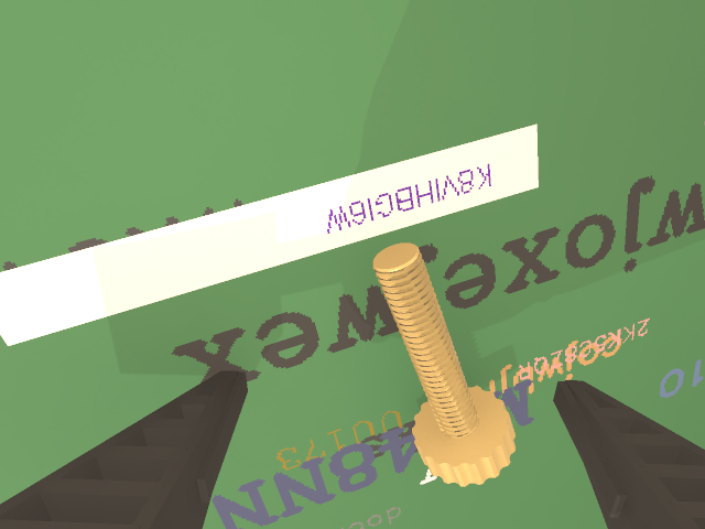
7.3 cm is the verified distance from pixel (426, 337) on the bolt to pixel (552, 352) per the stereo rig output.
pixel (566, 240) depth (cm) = 15.8
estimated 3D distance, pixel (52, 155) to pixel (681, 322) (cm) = 22.3
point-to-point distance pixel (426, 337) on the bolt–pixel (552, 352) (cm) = 7.3
